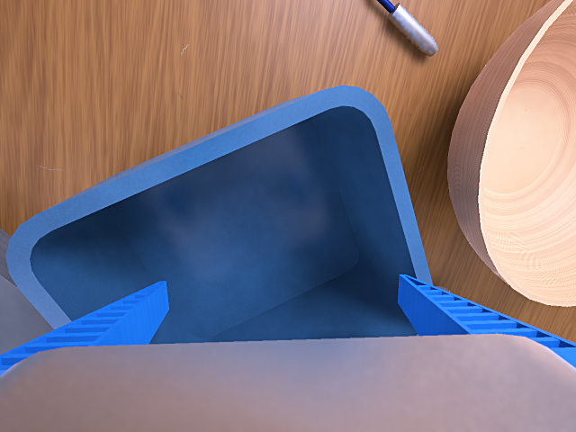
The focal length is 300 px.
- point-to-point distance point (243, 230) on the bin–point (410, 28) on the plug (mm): 160
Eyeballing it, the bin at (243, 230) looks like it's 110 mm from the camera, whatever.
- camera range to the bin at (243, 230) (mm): 202
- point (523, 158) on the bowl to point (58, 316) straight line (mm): 300
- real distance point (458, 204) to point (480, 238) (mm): 22
